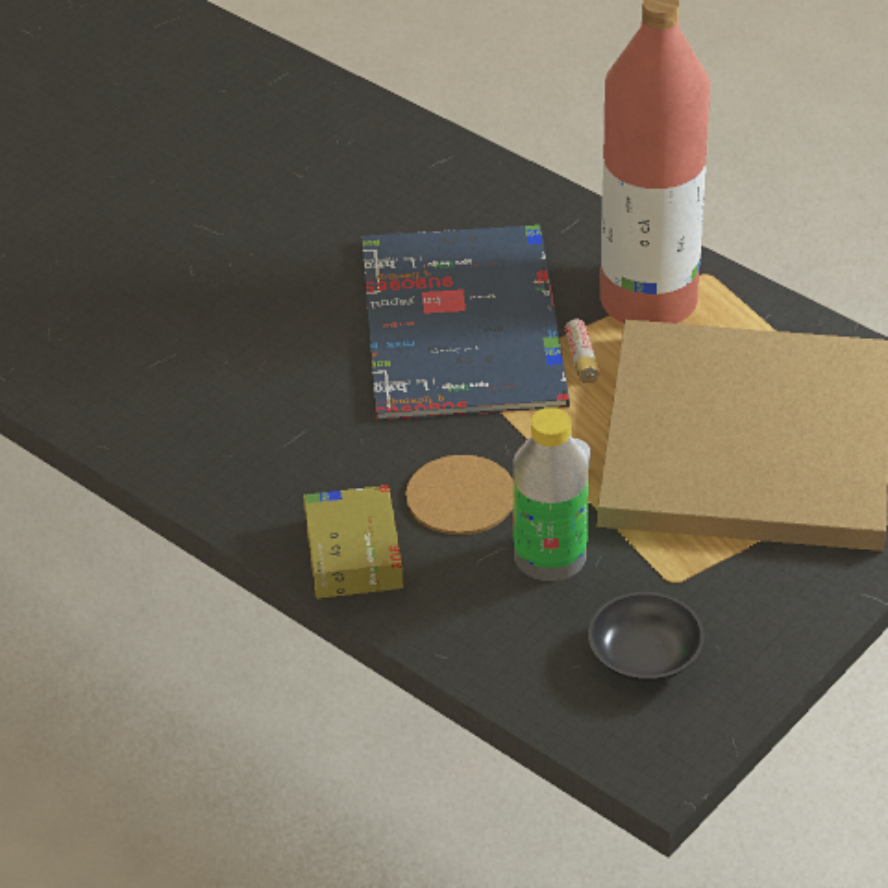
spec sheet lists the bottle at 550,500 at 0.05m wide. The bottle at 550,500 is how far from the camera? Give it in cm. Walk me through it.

Physical span = 5.0 cm (your figure)
Endpoints: (513, 493), (587, 493)
Span in pixels = 587 - 513 = 74 px
Focal length ≈ 2450 px
Depth = focal length · physical span / span in pixels = 2450 · 5.0 / 74 = 165.5 cm
